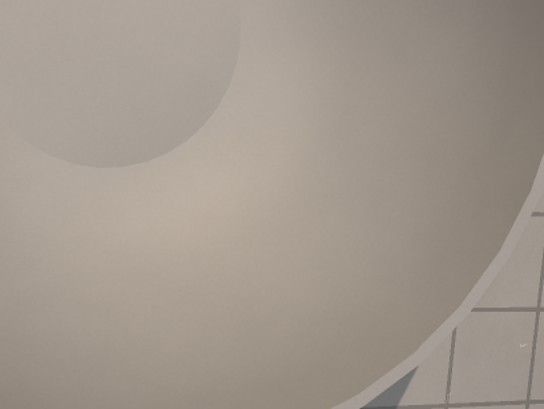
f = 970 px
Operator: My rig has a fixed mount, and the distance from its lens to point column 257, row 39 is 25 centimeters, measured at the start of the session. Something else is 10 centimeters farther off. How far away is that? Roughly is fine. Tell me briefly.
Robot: Going by the figure you gave, it's 35 centimeters.
